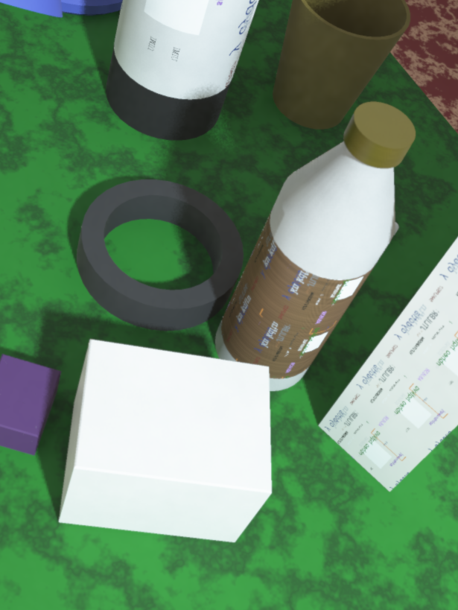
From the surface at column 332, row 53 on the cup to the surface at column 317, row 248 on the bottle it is 24.3cm.
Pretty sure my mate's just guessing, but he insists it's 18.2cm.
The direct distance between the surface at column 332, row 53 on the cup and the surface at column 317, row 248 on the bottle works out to 24.3cm.
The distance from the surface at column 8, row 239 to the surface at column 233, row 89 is 23.7cm.
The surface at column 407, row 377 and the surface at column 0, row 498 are 22cm apart.
